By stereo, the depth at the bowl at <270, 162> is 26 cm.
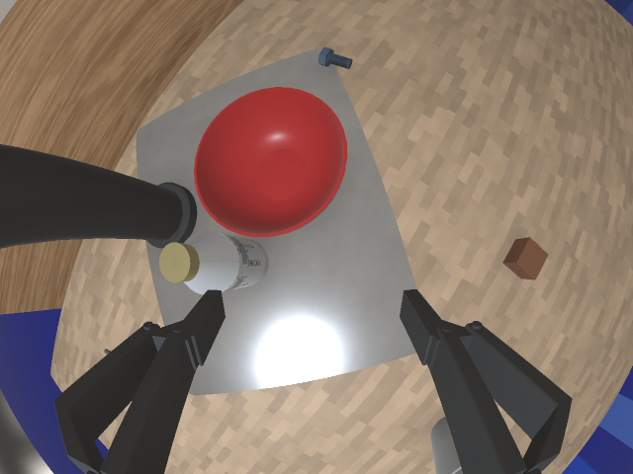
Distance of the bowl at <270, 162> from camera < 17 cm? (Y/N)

N

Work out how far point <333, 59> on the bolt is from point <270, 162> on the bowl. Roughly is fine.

13 cm

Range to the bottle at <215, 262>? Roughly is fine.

17 cm

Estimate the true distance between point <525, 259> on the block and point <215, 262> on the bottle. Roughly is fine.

24 cm

